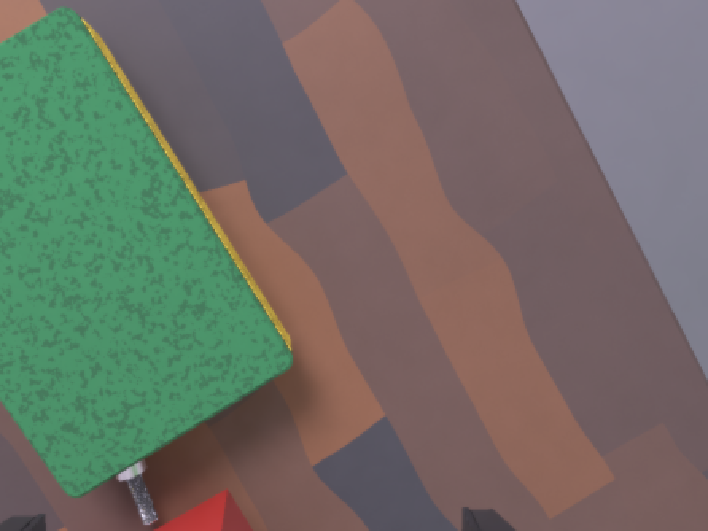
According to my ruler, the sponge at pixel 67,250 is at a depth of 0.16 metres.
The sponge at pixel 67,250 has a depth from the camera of 0.16 metres.
